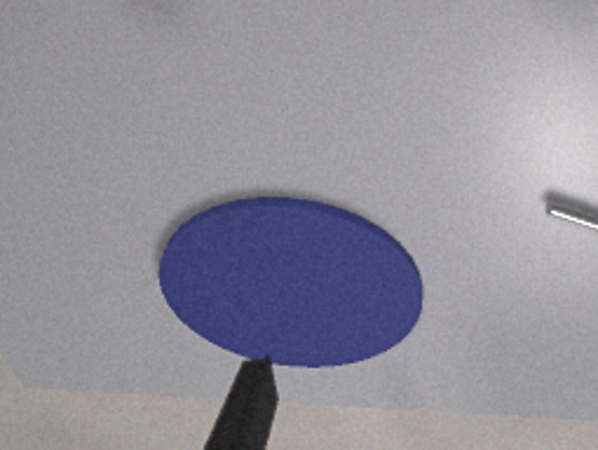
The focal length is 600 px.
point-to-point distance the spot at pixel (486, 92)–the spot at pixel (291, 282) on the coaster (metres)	0.096
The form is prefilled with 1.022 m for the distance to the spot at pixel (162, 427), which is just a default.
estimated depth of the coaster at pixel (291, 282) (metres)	0.211
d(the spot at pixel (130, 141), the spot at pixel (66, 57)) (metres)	0.027
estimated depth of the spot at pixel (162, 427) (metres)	0.319
